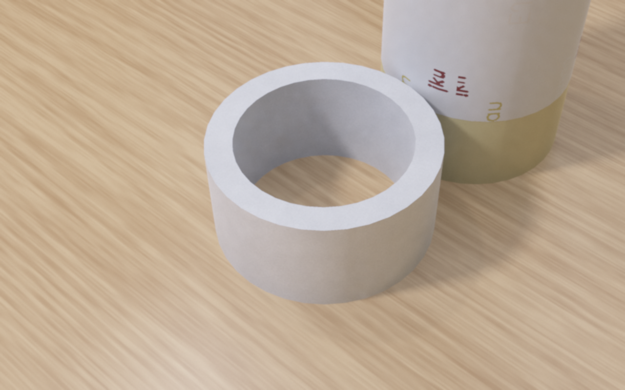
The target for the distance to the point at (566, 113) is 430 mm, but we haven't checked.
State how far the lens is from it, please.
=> 446 mm
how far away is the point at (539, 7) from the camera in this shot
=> 342 mm
